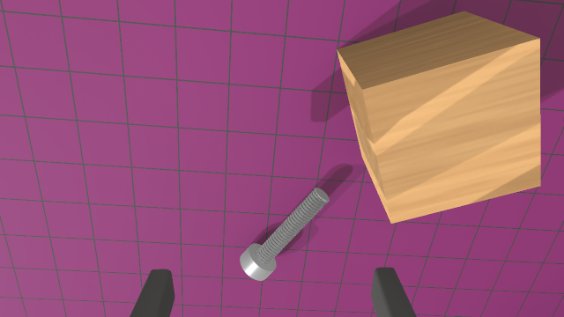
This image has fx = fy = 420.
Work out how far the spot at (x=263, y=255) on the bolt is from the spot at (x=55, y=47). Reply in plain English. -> They're about 3.4 inches apart.
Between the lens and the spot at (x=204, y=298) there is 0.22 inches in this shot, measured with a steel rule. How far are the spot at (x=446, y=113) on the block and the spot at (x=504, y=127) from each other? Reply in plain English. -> ~0.5 inches
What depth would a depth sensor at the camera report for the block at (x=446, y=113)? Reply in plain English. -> Its depth is about 3.4 inches.
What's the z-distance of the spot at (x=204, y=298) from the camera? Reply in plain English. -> Roughly 6.1 inches. The 0.22 inches figure must have the wrong number or unit.
